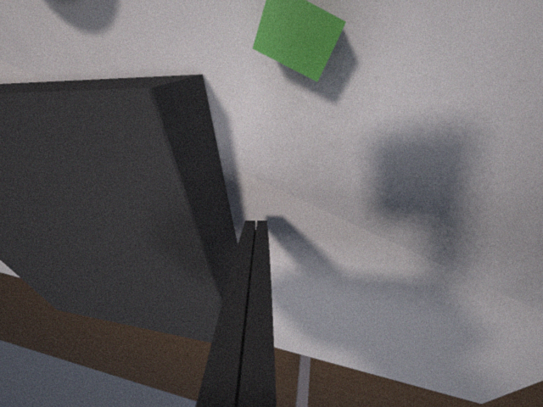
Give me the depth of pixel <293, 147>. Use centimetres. About 11.6 centimetres.
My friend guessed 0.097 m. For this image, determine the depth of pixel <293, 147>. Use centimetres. About 11.6 centimetres.
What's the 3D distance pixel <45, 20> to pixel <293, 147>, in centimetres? About 13.1 centimetres.
